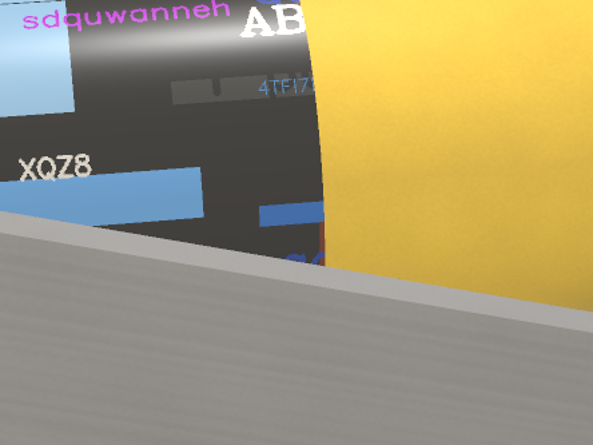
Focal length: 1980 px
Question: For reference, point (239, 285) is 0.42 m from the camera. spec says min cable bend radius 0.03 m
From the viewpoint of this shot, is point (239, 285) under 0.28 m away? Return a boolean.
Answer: False

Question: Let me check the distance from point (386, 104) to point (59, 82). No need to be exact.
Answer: 0.09 m.

